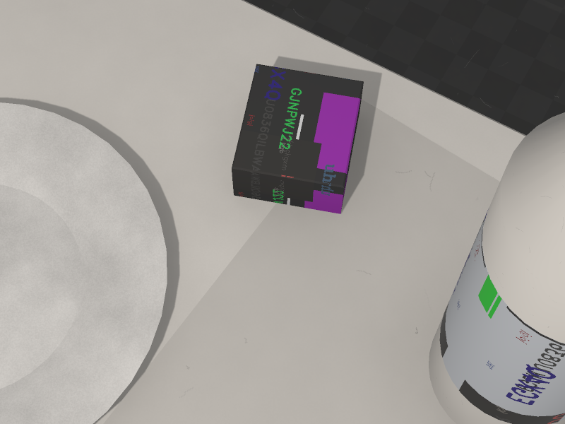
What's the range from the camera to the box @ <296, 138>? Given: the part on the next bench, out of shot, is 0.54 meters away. Depth: 0.535 meters.
